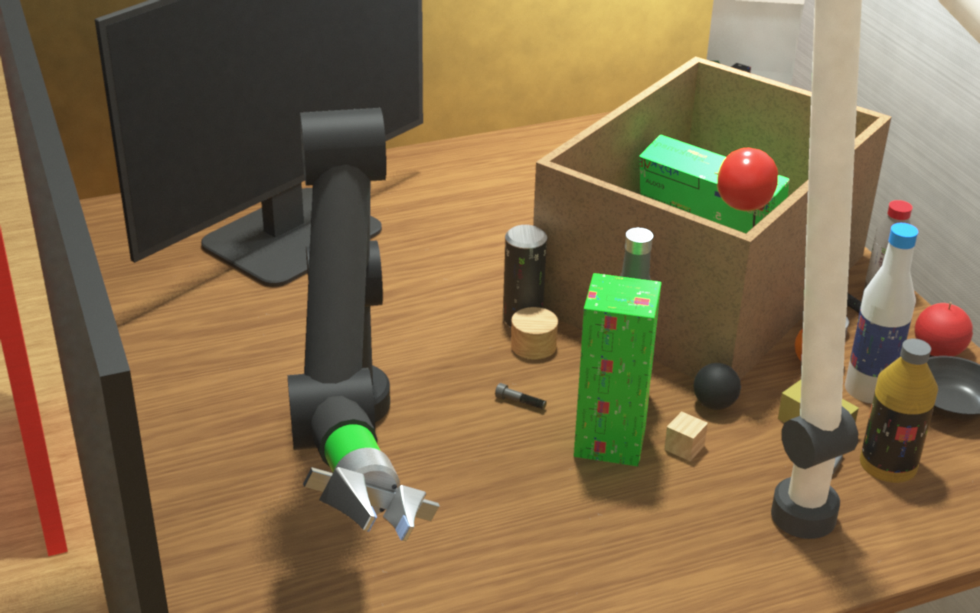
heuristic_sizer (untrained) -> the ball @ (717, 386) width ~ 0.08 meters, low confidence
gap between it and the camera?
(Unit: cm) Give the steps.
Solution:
Actual span ≈ 5.5 cm
Endpoints: (700, 402), (733, 370)
Span in pixels = √((733 - 700)² + (402 - 370)²) = 46 px
Focal length ≈ 1390 px
Distance = focal length · actual span / span in pixels = 1390 · 5.5 / 46 = 166.2 cm
